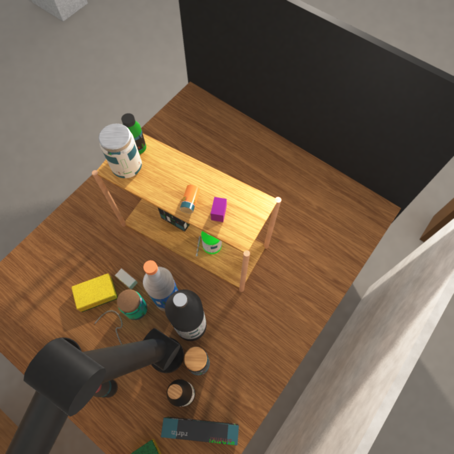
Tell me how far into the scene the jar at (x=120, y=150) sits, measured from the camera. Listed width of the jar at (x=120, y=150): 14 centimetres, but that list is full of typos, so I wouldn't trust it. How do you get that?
True size ~ 7.6 cm
Edges: (105, 157), (135, 143)
Apparent size = sqrt((135 - 105)**2 + (157 - 143)**2) = 33 px
Focal length ~ 390 px
Distance from the camera = focal length * true size / apparent size = 390 * 7.6 / 33 = 89.8 cm
